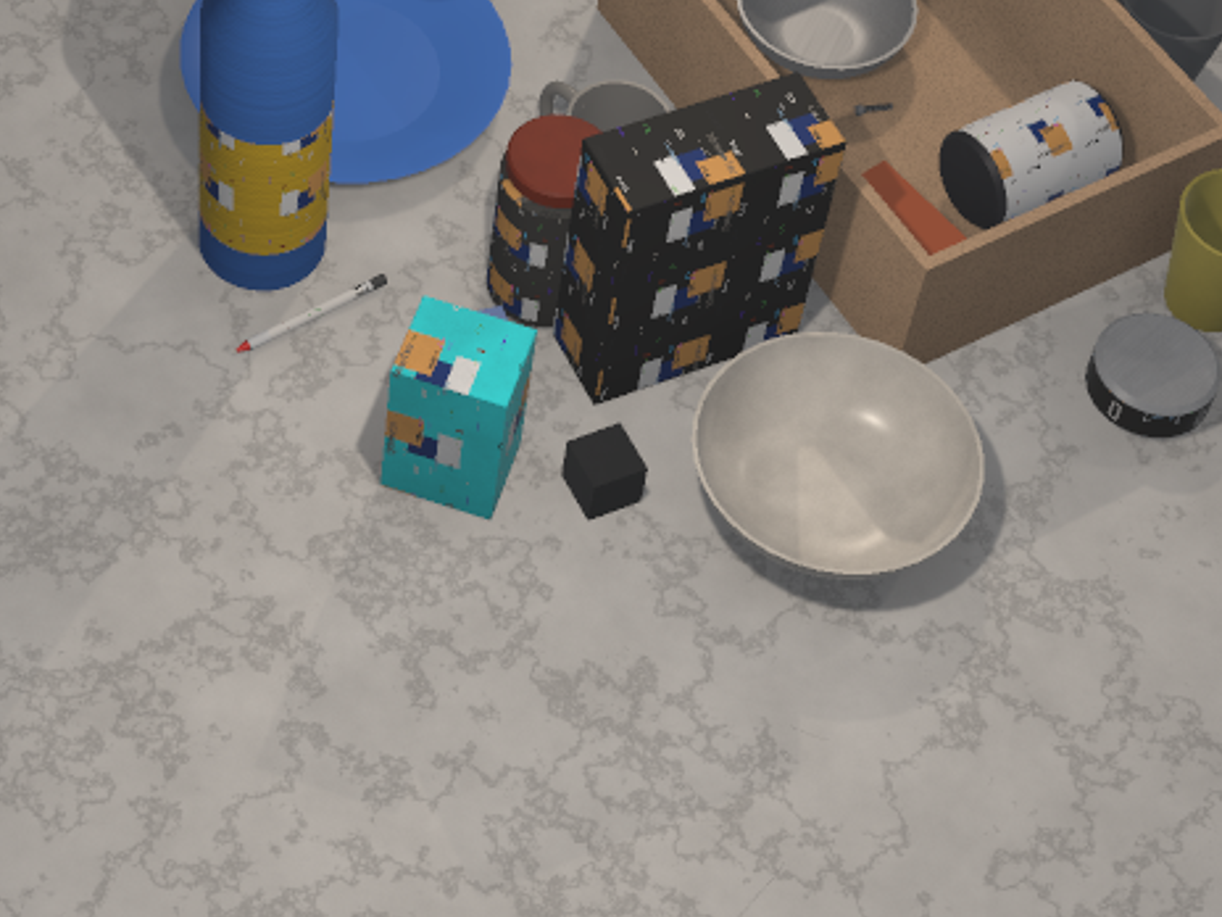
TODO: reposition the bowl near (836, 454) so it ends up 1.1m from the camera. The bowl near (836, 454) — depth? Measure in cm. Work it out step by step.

Physical size: about 18.8 cm
Edges: (693, 455), (983, 455)
Size in the image = 983 - 693 = 290 px
Focal length: about 3120 px
Distance = focal length * physical size / size in the image = 3120 * 18.8 / 290 = 202.3 cm
